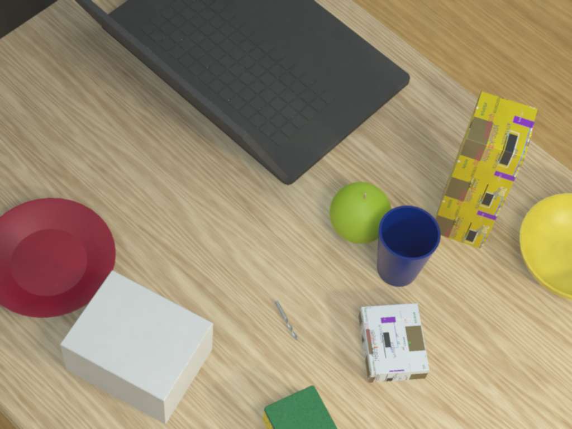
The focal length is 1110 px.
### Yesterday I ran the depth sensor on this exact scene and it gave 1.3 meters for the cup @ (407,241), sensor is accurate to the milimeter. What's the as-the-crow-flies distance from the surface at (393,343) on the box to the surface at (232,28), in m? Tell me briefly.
I get 0.48 meters.

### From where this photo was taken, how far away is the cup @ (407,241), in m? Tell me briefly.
1.3 meters, going by the figure you gave.

